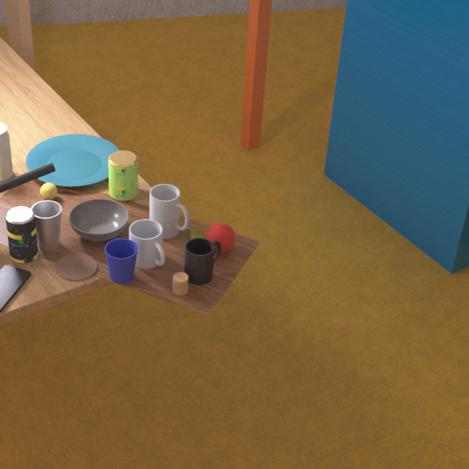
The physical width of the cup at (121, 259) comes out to 6 cm.
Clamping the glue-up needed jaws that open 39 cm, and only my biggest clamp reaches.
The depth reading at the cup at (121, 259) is 211 cm.
